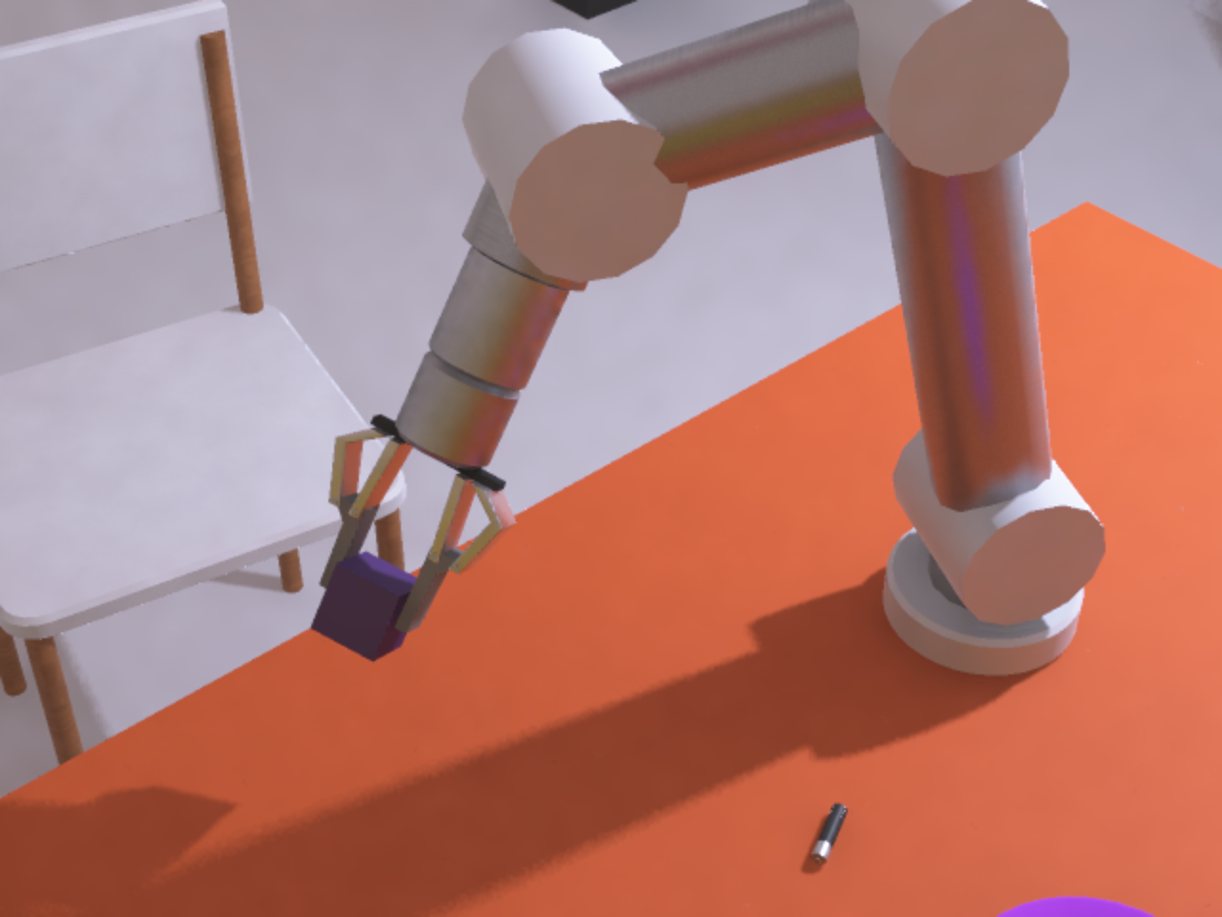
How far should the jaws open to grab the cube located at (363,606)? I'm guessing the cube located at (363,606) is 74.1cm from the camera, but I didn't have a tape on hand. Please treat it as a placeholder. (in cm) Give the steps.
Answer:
Distance ~ 113.3 cm
Endpoints: (327, 589), (398, 618)
Span in pixels = sqrt((398 - 327)**2 + (618 - 589)**2) = 77 px
Focal length ~ 1850 px
Real span = distance * span in pixels / focal length = 113.3 * 77 / 1850 = 4.7 cm
